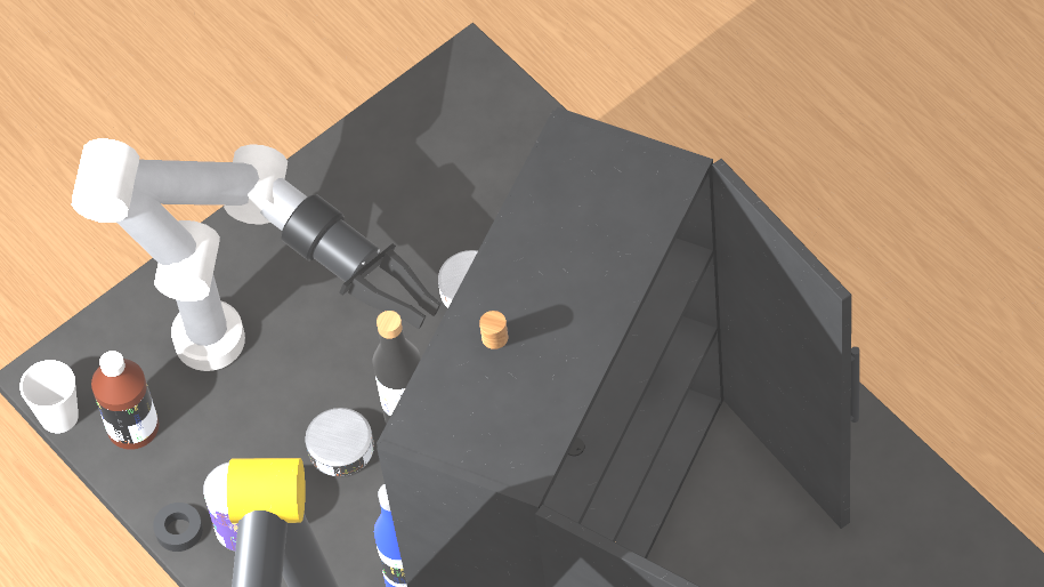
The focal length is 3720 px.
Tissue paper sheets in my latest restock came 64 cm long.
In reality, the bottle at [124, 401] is 6 cm wide.
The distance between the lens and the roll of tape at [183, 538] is 468 cm.
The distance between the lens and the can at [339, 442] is 471 cm.
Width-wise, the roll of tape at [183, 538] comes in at 6 cm.
